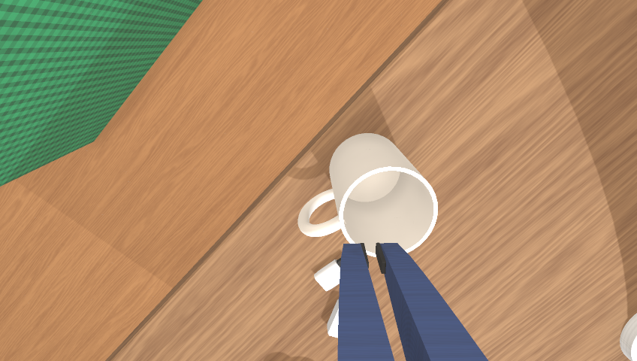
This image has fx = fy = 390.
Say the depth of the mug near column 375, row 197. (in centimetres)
39.4 cm
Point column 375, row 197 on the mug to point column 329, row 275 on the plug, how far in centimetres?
9.6 cm
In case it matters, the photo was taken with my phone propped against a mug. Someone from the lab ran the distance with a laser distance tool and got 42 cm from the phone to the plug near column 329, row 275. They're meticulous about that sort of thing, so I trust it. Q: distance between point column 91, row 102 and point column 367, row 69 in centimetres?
74.7 cm
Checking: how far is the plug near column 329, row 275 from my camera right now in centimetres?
42 cm
